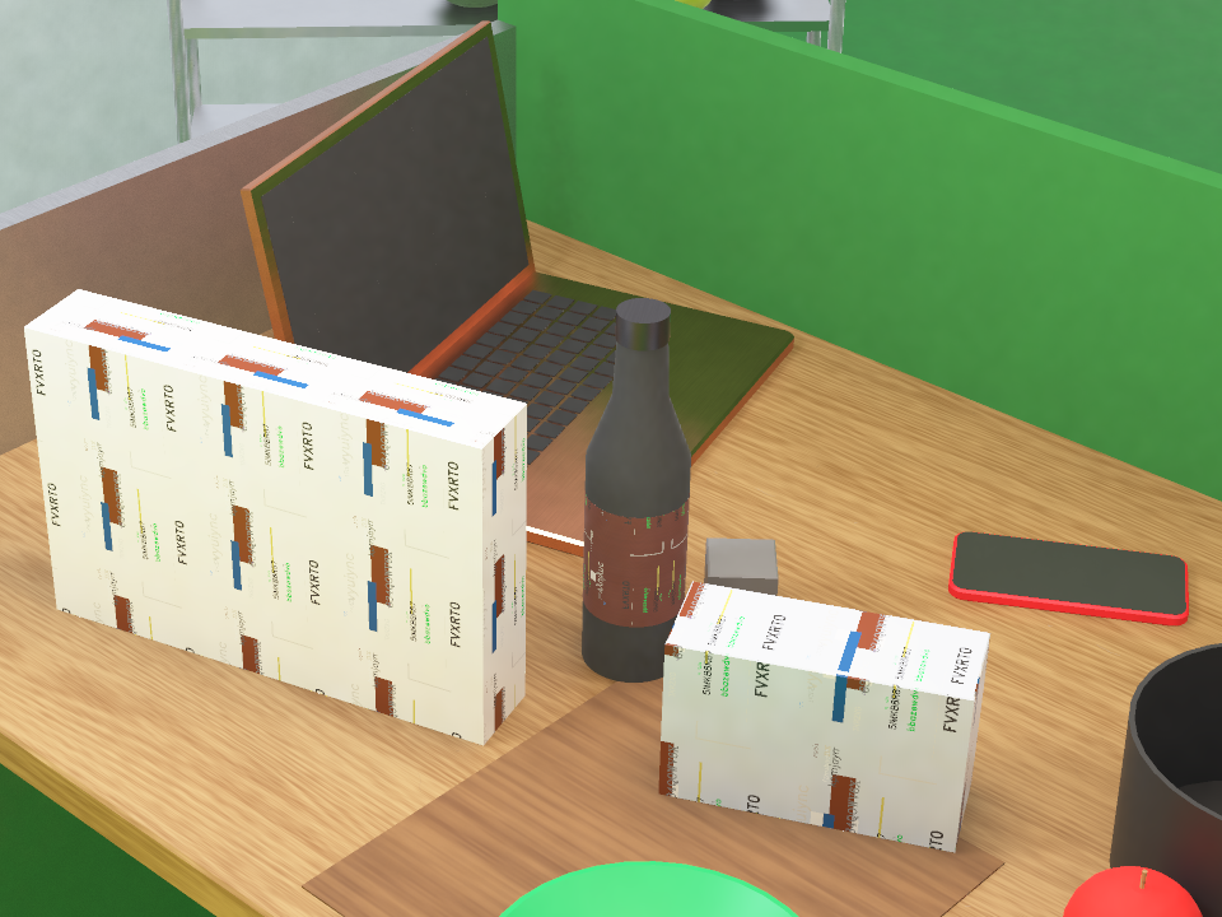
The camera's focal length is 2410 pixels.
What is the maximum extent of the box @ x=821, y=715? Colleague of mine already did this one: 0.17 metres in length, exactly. The span of the box @ x=821, y=715 along its longest direction is 0.17 metres.
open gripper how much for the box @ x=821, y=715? The width of the box @ x=821, y=715 is 0.12 metres.
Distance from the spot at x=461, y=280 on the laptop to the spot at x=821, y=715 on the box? As the crow flies, the spot at x=821, y=715 on the box to the spot at x=461, y=280 on the laptop is 0.6 metres.
